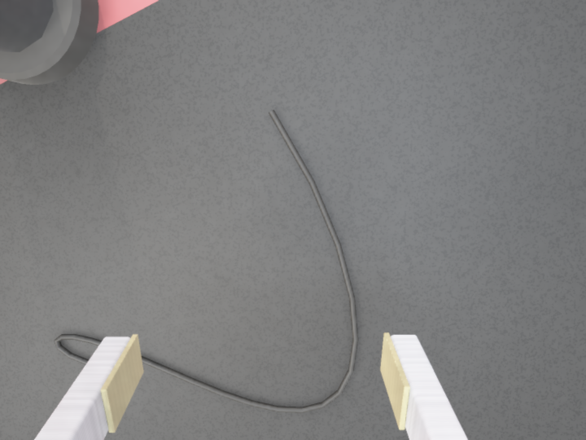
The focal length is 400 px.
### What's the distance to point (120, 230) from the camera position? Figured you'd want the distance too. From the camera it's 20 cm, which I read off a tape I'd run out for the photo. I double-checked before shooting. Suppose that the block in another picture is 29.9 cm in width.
20 cm.

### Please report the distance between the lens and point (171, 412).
Depth: 21.4 cm.

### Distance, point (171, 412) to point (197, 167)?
13.2 cm

